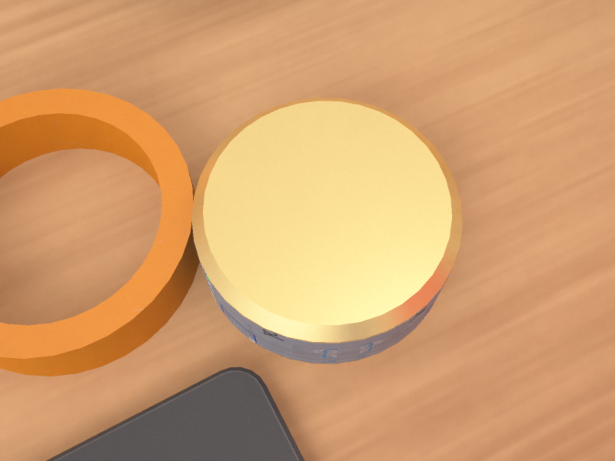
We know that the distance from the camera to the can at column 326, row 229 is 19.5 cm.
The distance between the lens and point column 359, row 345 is 19.2 cm.
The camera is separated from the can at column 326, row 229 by 19.5 cm.
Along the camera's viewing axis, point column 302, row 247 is 19.3 cm out.
